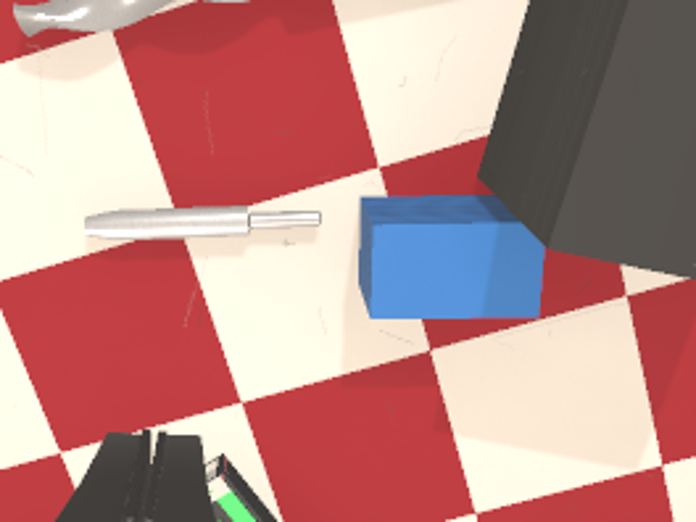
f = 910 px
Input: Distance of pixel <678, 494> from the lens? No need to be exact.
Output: That's 11 inches.
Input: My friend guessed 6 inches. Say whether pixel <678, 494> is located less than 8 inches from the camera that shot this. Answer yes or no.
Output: No.
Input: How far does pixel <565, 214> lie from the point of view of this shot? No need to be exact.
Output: The camera is 7 inches from pixel <565, 214>.
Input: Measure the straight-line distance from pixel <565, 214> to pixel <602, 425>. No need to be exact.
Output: 4 inches or so.
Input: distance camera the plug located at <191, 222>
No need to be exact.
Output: Maybe 9 inches.
